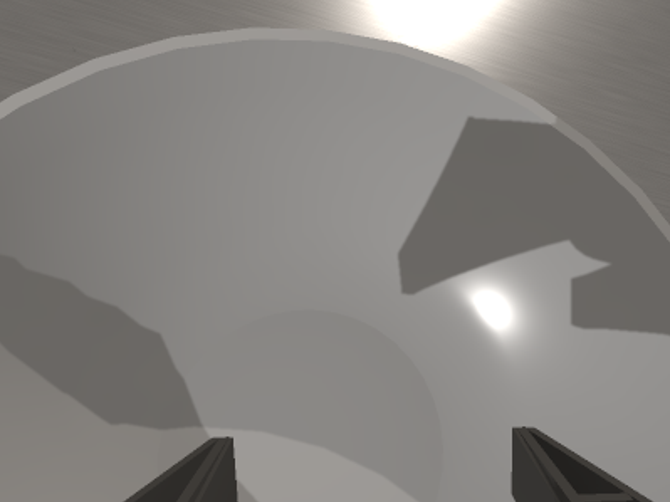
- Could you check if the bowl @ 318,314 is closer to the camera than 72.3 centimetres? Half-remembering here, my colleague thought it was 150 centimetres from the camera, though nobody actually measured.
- Yes.
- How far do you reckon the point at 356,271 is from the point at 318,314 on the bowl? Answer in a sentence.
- The distance from the point at 318,314 on the bowl to the point at 356,271 is 1.8 centimetres.
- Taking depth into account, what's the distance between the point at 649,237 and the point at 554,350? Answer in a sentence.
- The direct distance between the point at 649,237 and the point at 554,350 works out to 4.1 centimetres.
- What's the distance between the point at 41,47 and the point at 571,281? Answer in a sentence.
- The direct distance between the point at 41,47 and the point at 571,281 works out to 18.1 centimetres.
